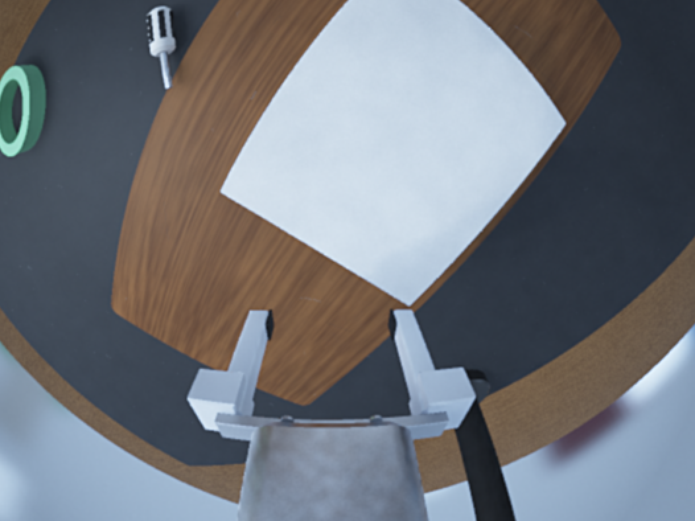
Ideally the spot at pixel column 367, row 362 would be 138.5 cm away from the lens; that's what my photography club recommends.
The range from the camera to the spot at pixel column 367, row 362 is 31.3 cm.
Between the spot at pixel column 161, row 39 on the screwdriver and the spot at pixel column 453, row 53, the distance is 19.3 cm.
